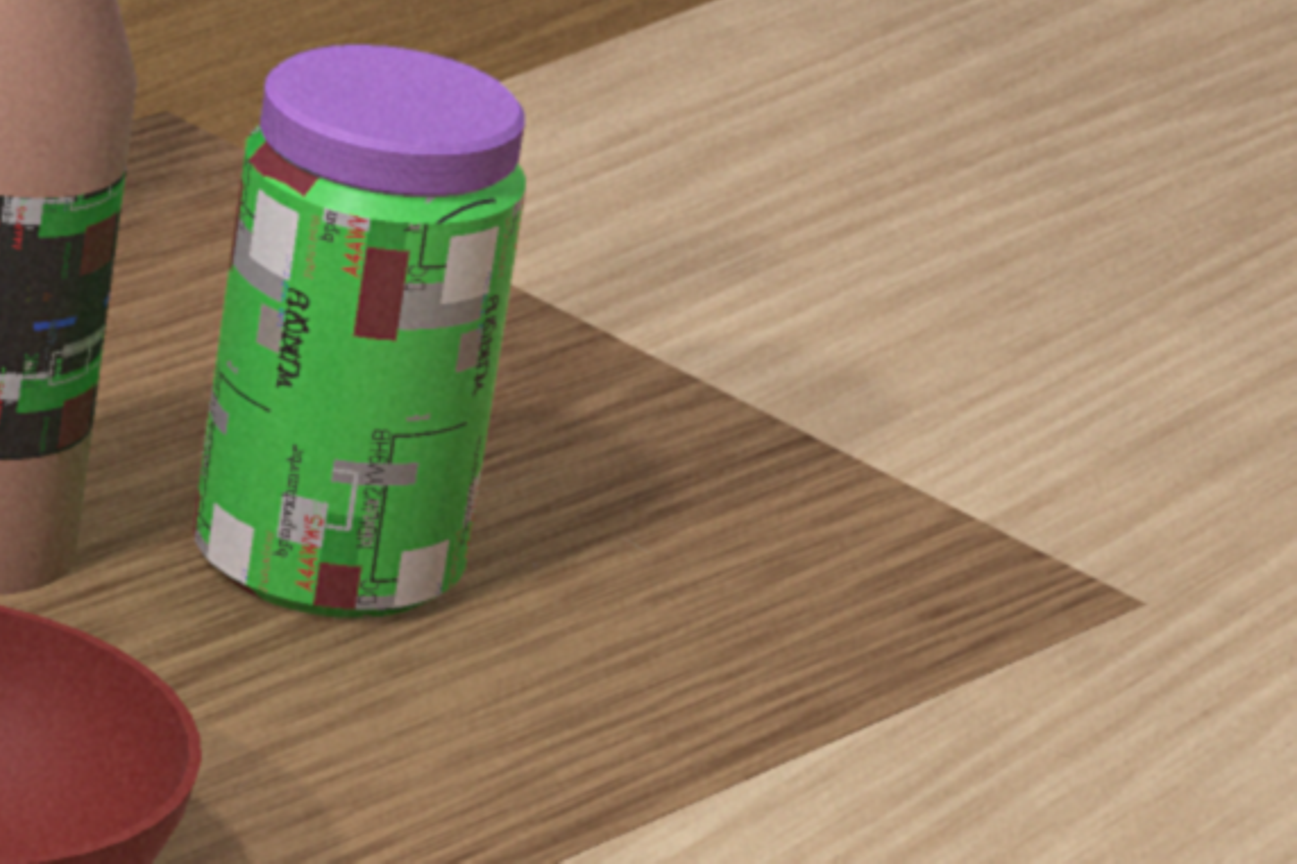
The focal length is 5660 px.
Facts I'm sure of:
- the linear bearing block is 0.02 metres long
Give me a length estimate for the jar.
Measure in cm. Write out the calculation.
Depth ≈ 149.8 cm
Endpoints: (323, 615), (401, 51)
Size in the image = √((401 - 323)² + (615 - 51)²) = 569 px
Actual size = depth · size in the image / focal length = 149.8 · 569 / 5660 = 15.1 cm
